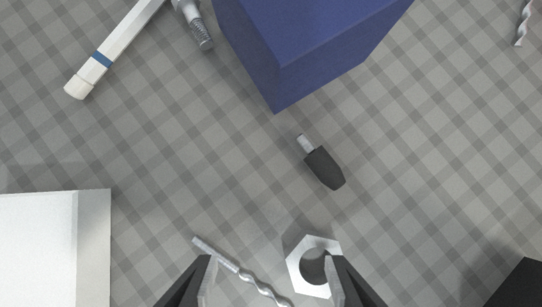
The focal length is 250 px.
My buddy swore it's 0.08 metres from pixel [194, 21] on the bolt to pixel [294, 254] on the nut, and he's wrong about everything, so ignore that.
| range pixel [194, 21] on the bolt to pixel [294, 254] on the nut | 0.12 metres |
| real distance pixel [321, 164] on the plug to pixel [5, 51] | 0.18 metres |
